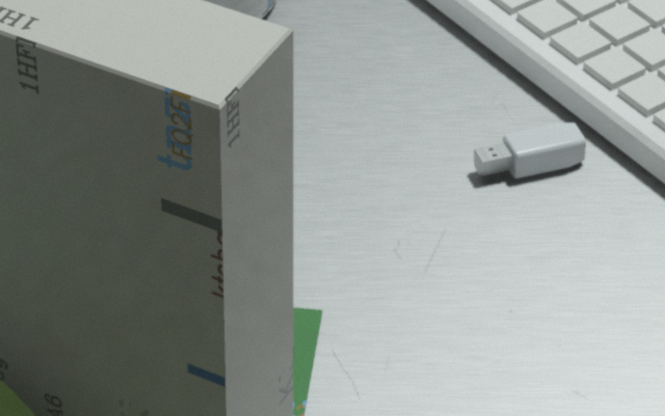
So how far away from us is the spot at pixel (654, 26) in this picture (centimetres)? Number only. 100.7
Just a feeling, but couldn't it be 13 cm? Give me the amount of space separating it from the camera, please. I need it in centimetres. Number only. 100.7
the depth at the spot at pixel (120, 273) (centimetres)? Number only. 75.5
